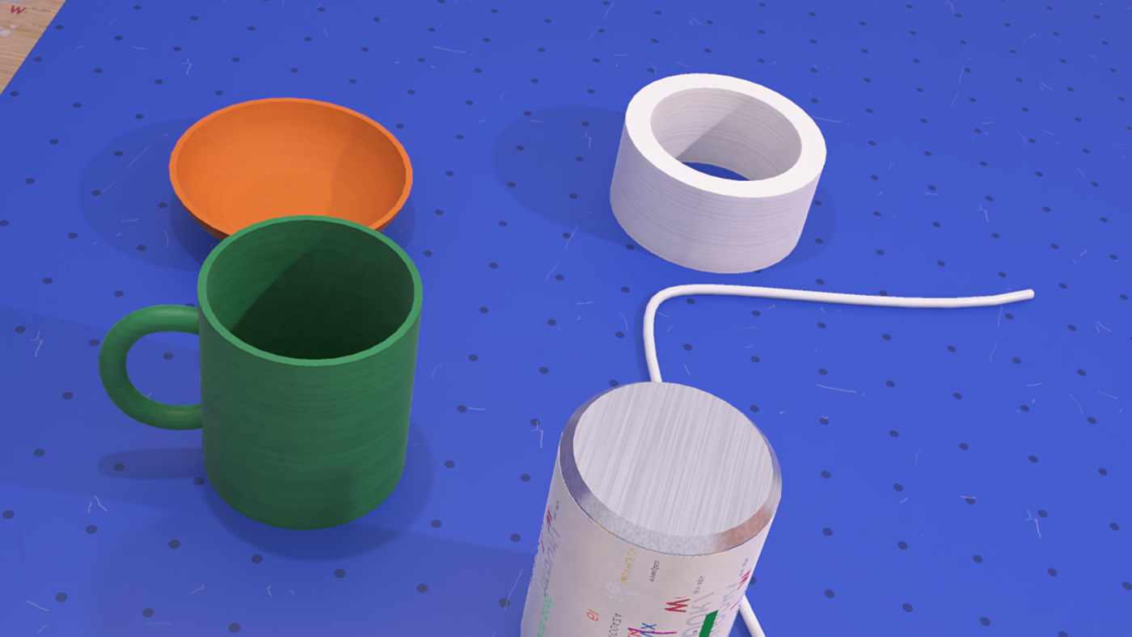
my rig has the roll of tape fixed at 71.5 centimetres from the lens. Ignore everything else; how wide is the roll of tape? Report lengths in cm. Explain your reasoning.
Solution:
Distance ≈ 71.5 cm (as stated)
Edge pixels: (620, 142), (809, 205)
Size in pixels = √((809 - 620)² + (205 - 142)²) = 199 px
Focal length ≈ 1480 px
Physical size = distance · size in pixels / focal length = 71.5 · 199 / 1480 = 9.6 cm
